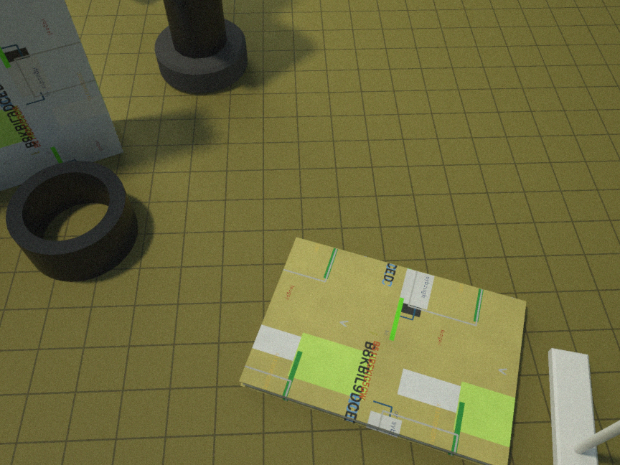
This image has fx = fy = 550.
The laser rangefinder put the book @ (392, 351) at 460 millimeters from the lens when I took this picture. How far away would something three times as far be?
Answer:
Going by the figure you gave, it's 1380 millimeters.
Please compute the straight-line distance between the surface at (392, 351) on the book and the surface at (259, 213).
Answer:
I get 191 millimeters.
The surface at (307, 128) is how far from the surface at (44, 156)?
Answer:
Straight line: 273 millimeters.
